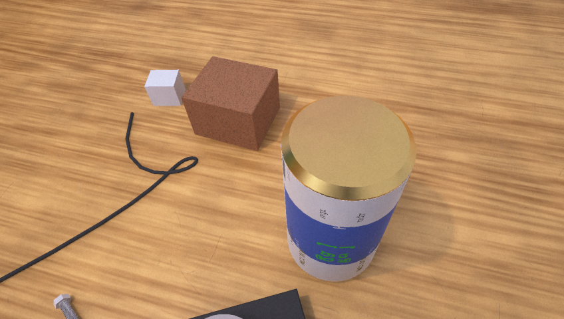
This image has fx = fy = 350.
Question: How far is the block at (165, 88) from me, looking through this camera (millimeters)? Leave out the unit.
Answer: 344

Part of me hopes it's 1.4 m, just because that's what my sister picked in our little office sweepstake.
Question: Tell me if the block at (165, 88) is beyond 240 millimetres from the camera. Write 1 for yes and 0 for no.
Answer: 1

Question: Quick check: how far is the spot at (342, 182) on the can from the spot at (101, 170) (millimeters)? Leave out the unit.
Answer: 251

